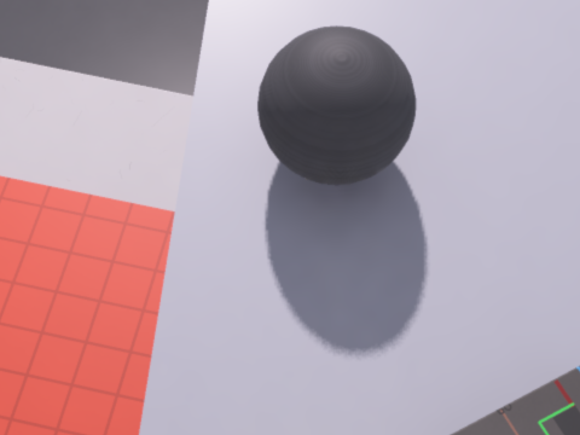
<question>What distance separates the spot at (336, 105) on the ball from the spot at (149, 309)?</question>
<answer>37.2 cm</answer>
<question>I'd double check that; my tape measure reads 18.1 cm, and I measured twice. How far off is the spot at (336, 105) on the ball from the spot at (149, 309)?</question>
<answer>18.1 cm</answer>
